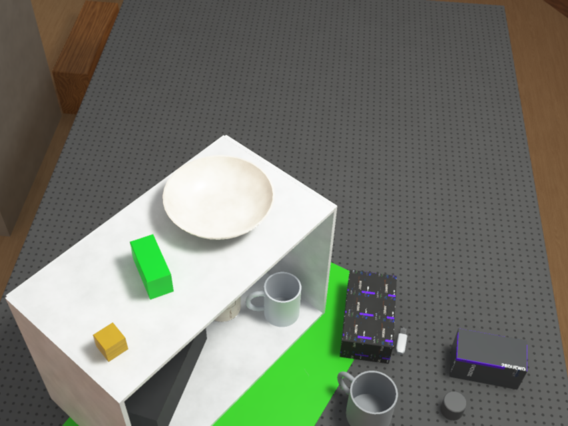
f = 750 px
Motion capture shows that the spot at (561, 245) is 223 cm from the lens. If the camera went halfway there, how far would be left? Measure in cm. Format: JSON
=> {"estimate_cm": 111.5}
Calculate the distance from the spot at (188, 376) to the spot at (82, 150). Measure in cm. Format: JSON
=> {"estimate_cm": 55.6}
